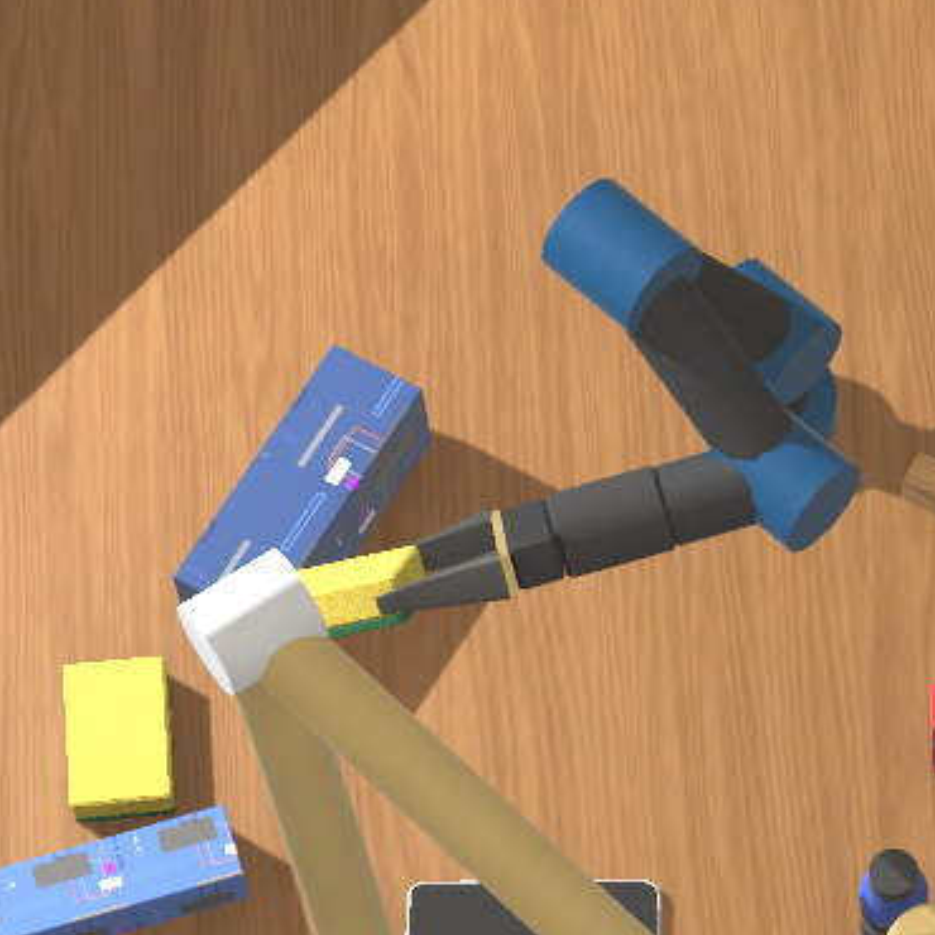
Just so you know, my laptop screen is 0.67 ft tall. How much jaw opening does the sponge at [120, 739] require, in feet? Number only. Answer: 0.2
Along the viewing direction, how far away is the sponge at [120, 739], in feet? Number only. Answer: 13.1
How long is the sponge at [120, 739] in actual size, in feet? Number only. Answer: 0.3
